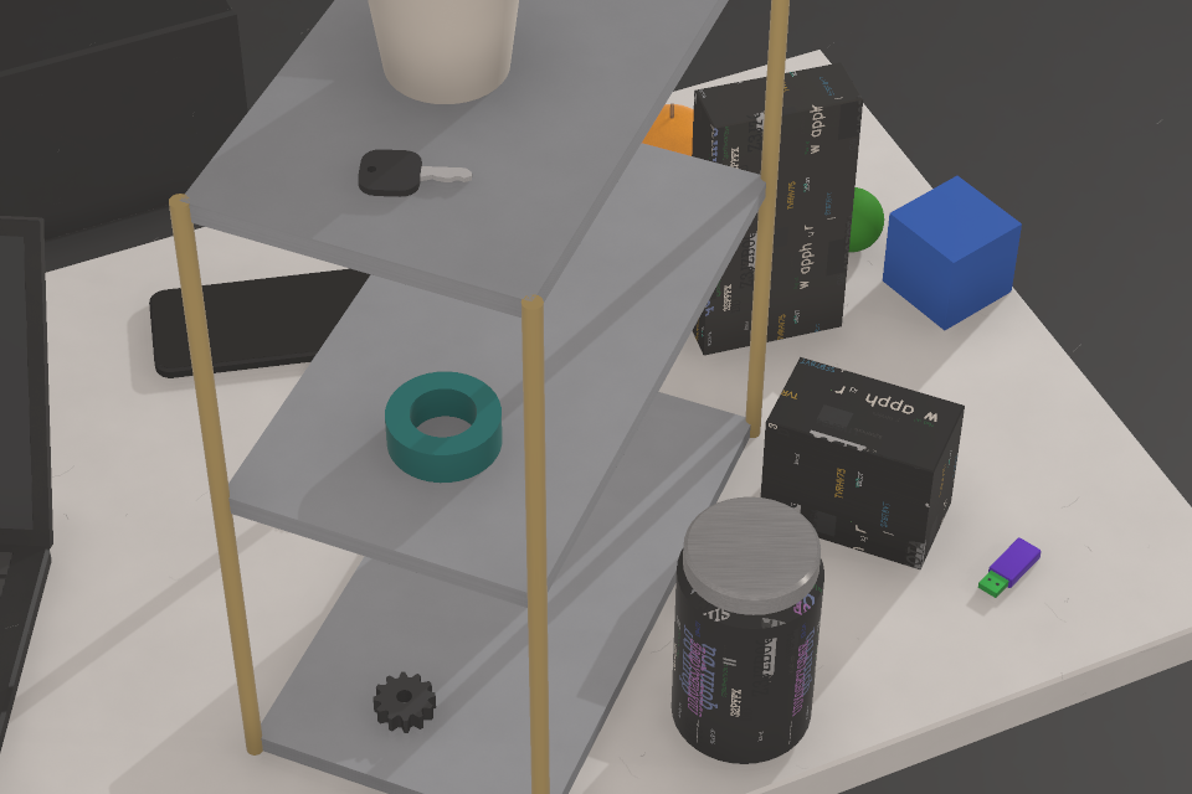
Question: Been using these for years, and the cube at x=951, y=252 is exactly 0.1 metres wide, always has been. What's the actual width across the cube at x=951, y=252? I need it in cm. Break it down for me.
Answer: Real size: about 10.0 cm (given)
There's nothing to calculate: the width is 10.0 cm.
